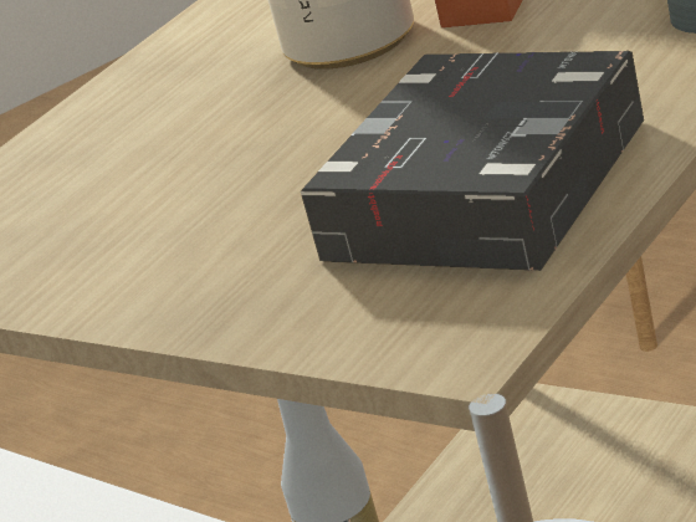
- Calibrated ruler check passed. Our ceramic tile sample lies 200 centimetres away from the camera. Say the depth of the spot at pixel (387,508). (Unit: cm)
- 280.6 centimetres
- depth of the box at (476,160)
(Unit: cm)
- 57.9 centimetres
